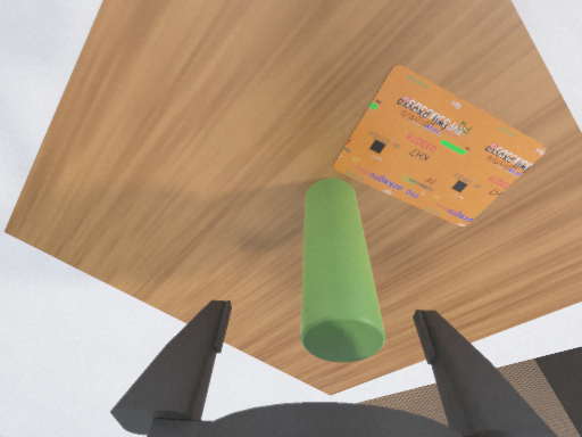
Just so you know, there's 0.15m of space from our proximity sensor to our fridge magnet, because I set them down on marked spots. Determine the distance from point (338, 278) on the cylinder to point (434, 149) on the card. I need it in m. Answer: 0.086
